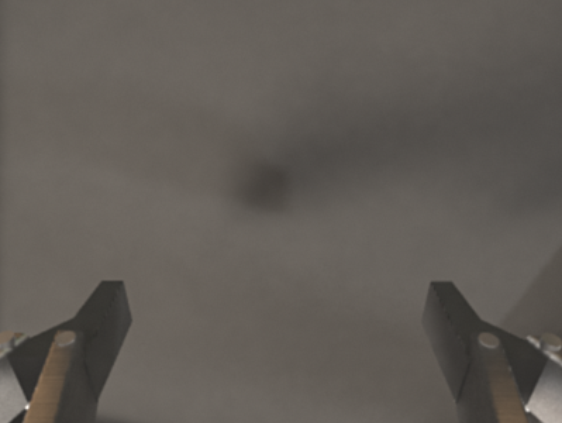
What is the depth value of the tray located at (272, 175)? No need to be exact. Somewhere near 6 inches.
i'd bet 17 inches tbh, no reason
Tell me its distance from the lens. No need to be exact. The camera is 6 inches from the tray located at (272, 175).
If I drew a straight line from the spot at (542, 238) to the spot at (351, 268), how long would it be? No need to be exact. My estimate is 3 inches.
